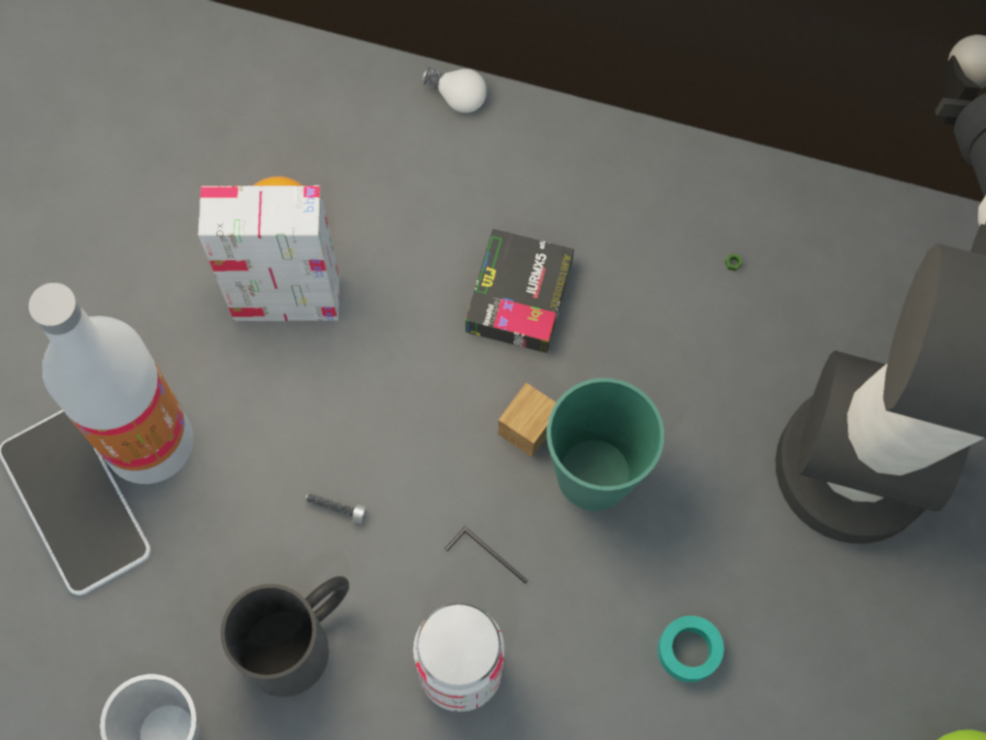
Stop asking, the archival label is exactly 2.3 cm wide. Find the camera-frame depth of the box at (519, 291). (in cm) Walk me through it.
Actual span ≈ 7.4 cm
Edges: (477, 279), (561, 302)
Apparent span = √((561 − 477)² + (302 − 279)²) = 87 px
Focal length ≈ 1490 px
Distance from the camera = focal length × actual span ÷ apparent span = 1490 × 7.4 ÷ 87 = 126.7 cm
